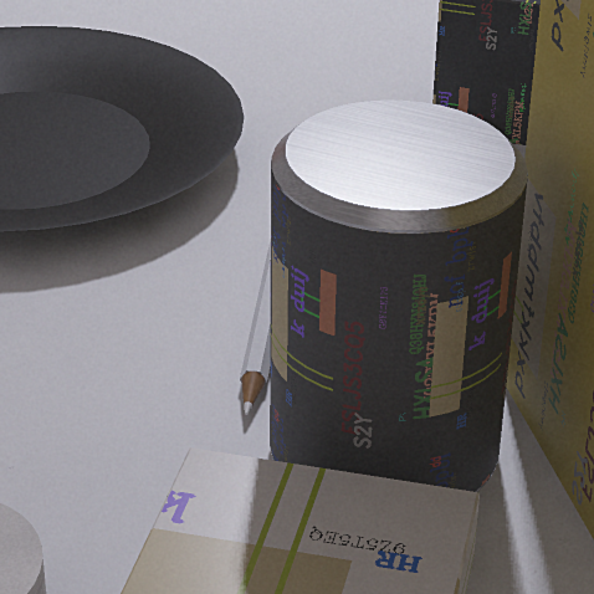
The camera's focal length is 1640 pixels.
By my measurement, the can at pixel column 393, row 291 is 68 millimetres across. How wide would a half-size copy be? 34 millimetres
